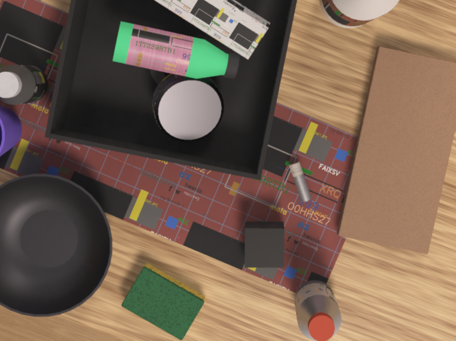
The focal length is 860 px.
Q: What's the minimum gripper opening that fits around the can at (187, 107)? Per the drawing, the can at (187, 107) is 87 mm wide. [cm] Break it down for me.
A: True size ≈ 8.7 cm (as stated)
No estimate is needed, so the answer is 8.7 cm.
